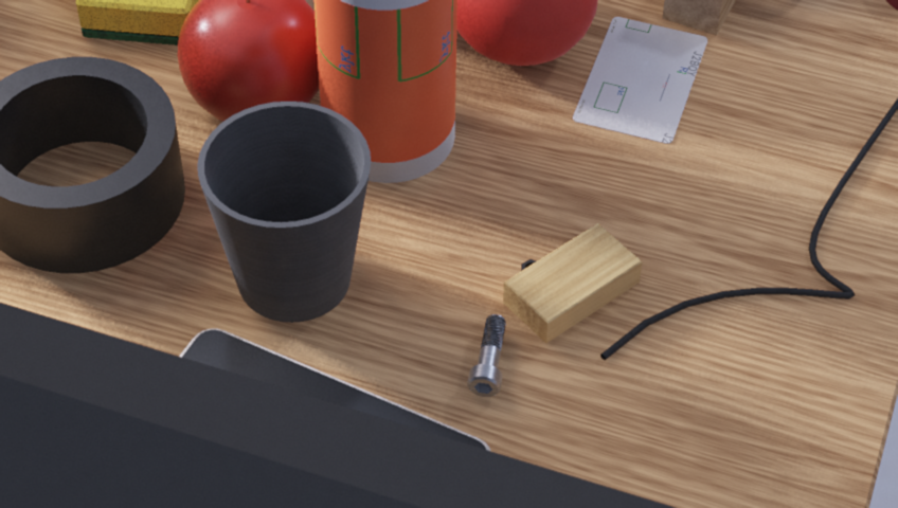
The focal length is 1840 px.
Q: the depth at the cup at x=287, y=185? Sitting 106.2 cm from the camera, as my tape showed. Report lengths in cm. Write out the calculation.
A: Depth = 106.2 cm (from the question)
So the depth is 106.2 cm.
